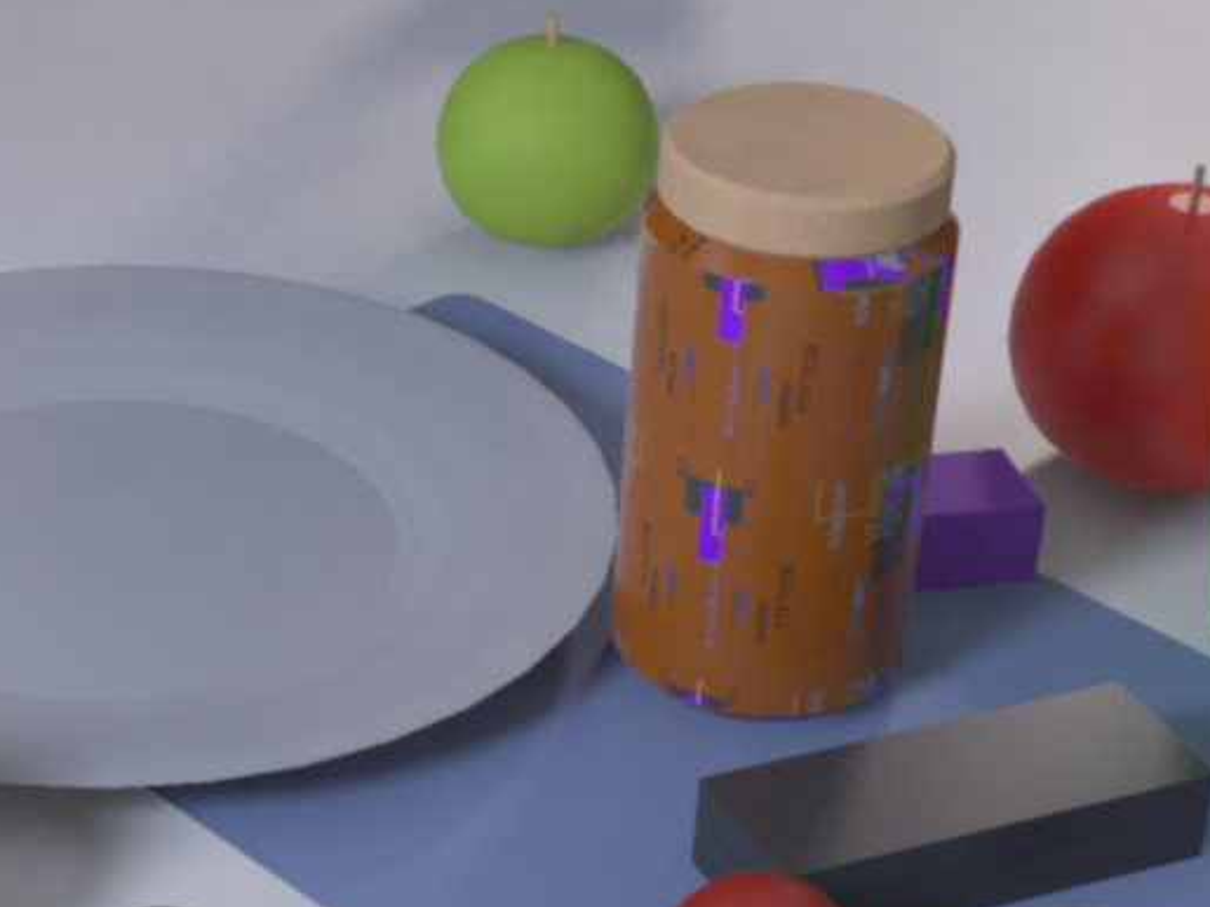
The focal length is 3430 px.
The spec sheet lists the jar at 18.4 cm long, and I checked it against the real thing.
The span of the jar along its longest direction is 18.4 cm.
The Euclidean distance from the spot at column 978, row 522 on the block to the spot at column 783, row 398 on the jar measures 14.4 cm.
